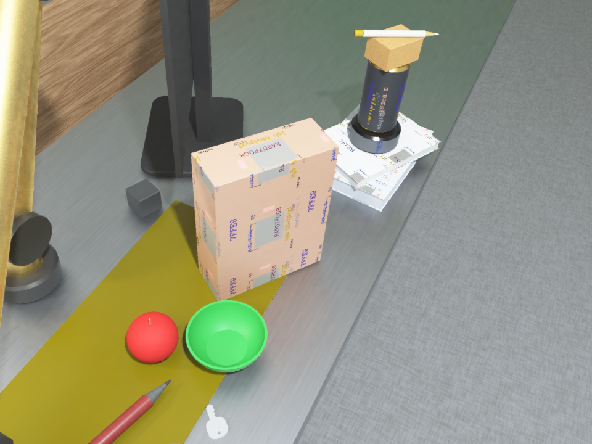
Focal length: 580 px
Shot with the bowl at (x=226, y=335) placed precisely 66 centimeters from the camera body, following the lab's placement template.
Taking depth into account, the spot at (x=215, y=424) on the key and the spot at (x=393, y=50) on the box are 49 centimeters apart.
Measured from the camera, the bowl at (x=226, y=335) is 66 centimeters away.
